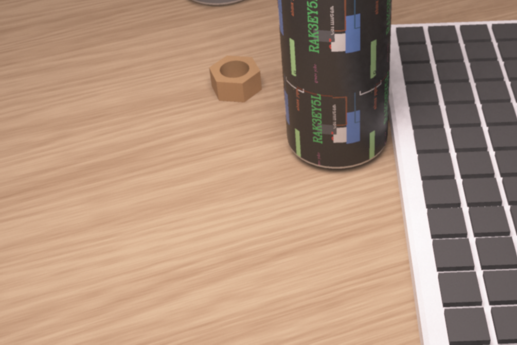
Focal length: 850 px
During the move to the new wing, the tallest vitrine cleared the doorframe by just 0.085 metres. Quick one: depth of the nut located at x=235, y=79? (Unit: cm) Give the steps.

Real size ≈ 2.8 cm
Opposite edges: (211, 81), (260, 76)
Size in pixels = √((260 - 211)² + (81 - 76)²) = 49 px
Depth = focal length · real size / size in pixels = 850 · 2.8 / 49 = 48.6 cm
